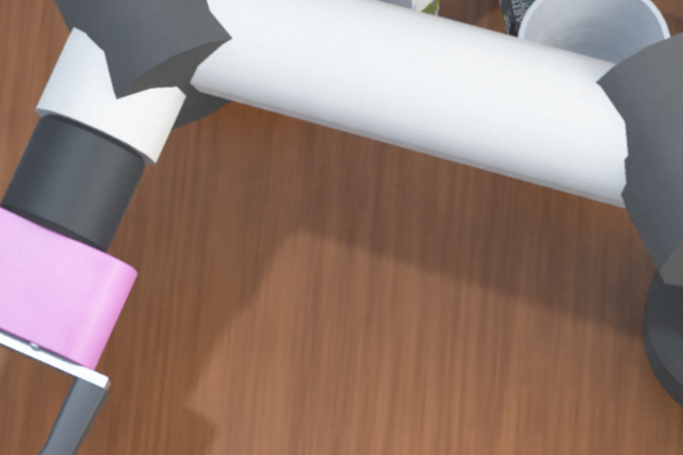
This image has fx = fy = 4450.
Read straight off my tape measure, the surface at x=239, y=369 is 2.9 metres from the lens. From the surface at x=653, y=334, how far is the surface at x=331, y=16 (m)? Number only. 0.4
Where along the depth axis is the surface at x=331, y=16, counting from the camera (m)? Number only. 2.6
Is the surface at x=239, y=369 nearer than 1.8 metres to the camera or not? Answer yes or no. No.
